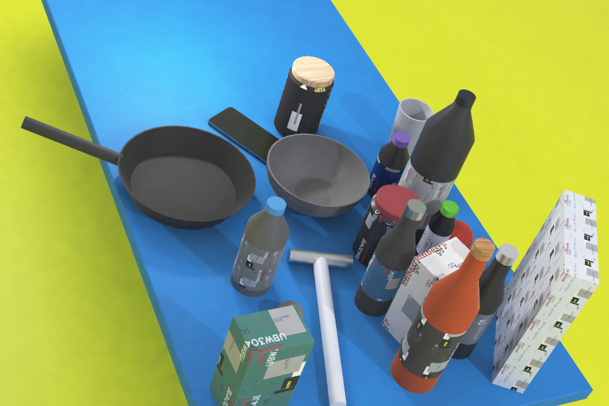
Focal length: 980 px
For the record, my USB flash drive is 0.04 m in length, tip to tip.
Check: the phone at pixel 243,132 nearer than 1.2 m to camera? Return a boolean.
False
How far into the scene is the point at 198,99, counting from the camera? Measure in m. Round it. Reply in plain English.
The point at 198,99 sits 1.9 m from the camera.
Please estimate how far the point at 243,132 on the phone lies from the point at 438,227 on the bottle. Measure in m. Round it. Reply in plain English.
Measured point to point, the point at 243,132 on the phone and the point at 438,227 on the bottle are 0.4 m apart.
